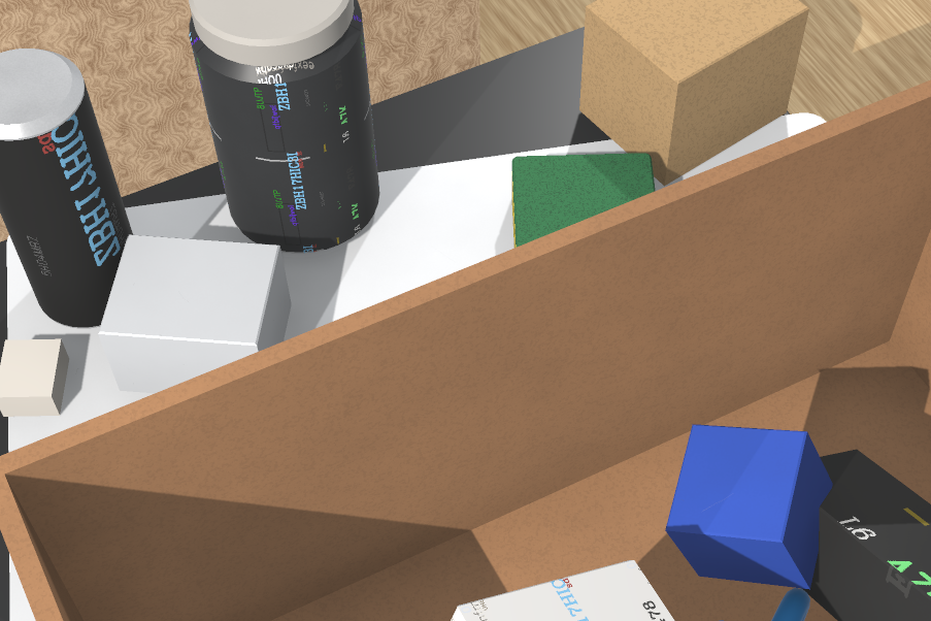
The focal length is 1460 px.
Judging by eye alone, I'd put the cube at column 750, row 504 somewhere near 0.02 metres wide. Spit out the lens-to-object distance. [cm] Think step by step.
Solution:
Physical span ≈ 5.3 cm
Edges: (674, 494), (818, 511)
Apparent span = √((818 - 674)² + (511 - 494)²) = 145 px
Depth = focal length · physical span / apparent span = 1460 · 5.3 / 145 = 53.4 cm
